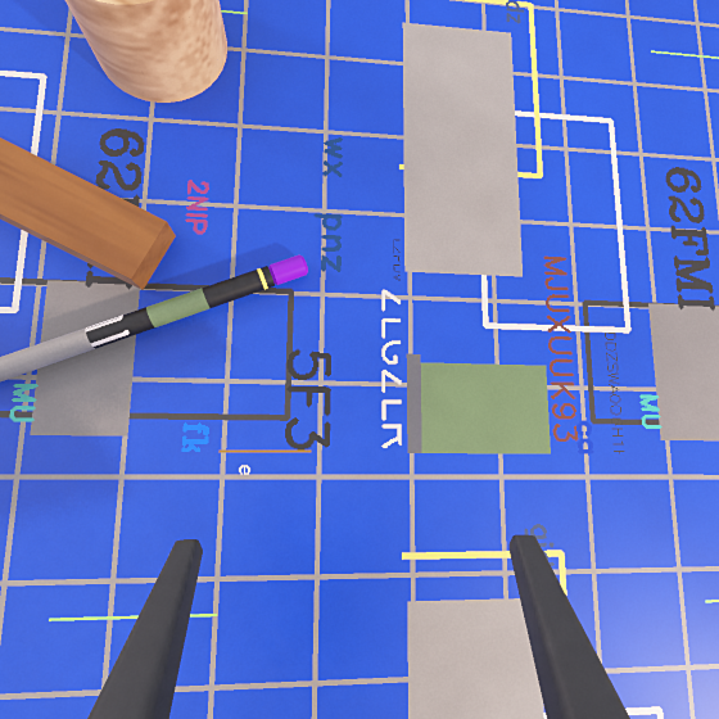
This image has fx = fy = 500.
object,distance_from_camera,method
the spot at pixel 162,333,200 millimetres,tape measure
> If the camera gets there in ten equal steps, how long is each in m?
0.02 m
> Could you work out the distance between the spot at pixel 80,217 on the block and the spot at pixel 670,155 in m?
0.262 m
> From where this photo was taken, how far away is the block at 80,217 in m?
0.19 m
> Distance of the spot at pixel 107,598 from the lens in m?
0.182 m
